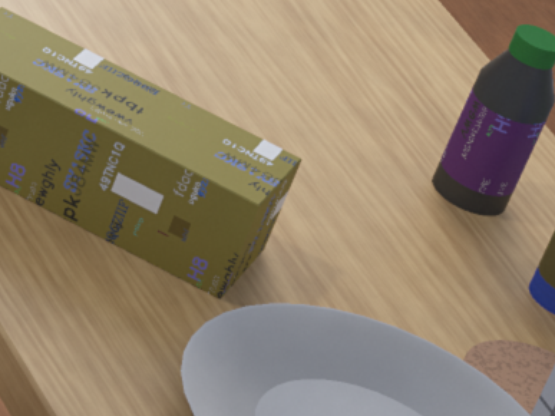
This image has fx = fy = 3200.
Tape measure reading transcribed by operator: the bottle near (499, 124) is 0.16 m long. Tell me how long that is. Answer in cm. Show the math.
Actual size = 16.0 cm (given)
There's nothing to calculate: the length is 16.0 cm.
